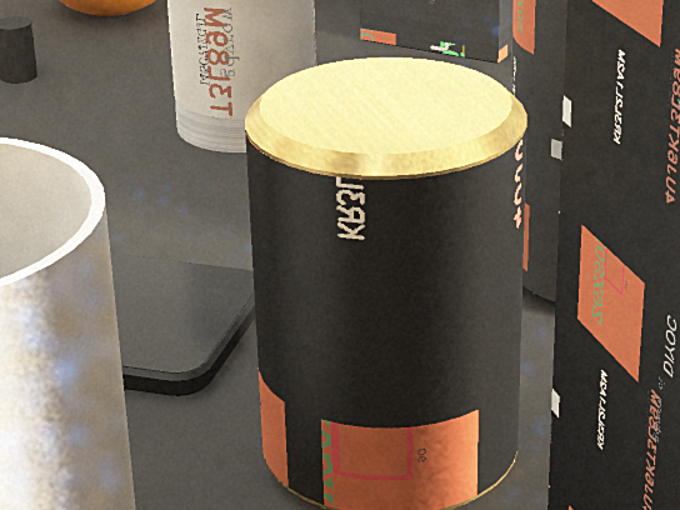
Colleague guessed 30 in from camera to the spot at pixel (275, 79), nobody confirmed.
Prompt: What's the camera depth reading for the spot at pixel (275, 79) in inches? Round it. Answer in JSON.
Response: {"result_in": 26}

